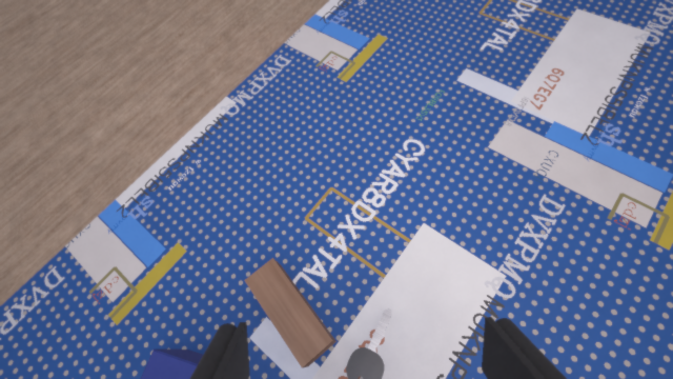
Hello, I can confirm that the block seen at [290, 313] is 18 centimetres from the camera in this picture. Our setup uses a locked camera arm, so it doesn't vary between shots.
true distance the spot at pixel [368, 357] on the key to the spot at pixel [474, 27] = 26.4 centimetres
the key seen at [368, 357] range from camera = 18 centimetres
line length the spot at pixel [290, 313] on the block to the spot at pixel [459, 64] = 22 centimetres
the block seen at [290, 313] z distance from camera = 18 centimetres
